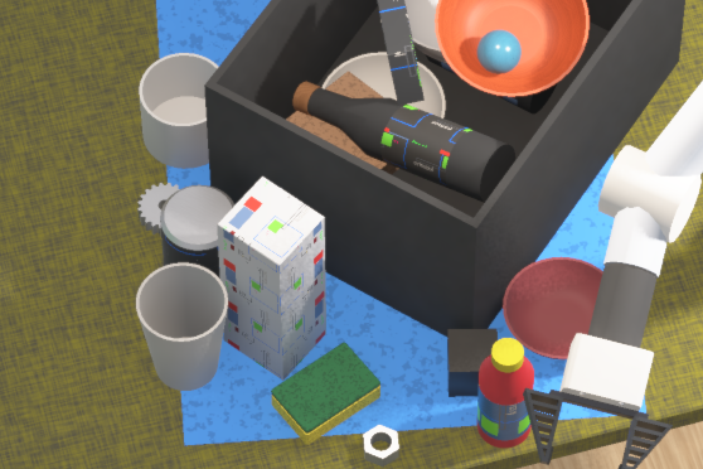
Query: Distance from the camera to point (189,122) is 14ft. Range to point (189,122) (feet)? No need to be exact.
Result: 14
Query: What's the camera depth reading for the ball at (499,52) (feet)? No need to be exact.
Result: 13
